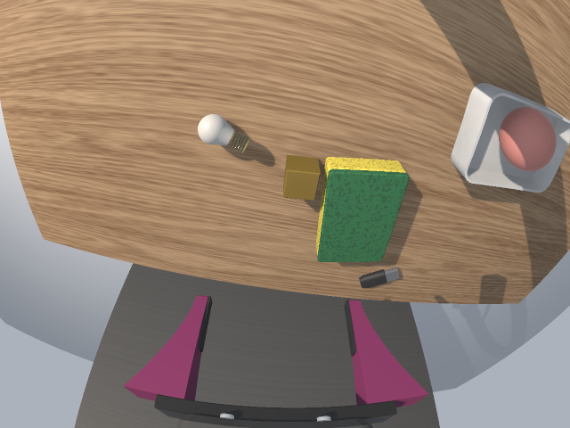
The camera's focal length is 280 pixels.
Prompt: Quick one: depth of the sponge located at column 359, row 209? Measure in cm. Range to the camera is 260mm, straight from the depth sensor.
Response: That's 26 centimetres.

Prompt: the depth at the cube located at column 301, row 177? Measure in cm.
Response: Depth: 24 centimetres.

